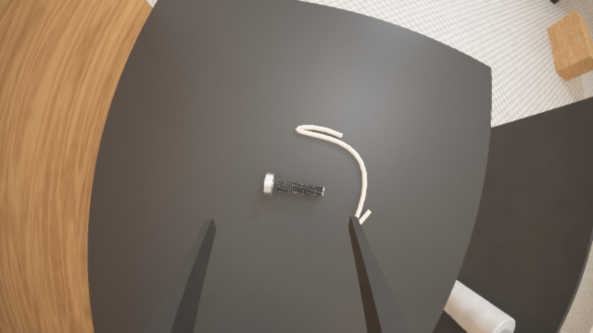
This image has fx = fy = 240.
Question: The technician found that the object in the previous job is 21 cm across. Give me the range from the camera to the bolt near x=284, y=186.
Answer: 31.6 cm

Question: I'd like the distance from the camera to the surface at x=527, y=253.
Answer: 34.2 cm

